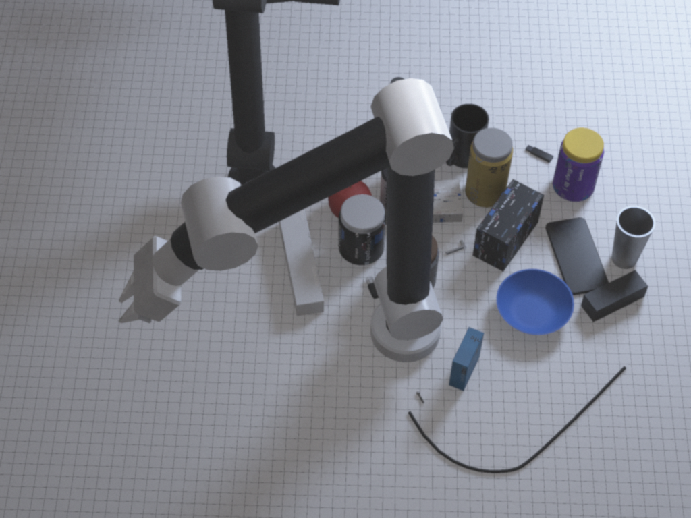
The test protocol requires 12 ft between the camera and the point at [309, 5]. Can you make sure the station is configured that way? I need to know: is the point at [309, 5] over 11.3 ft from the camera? No
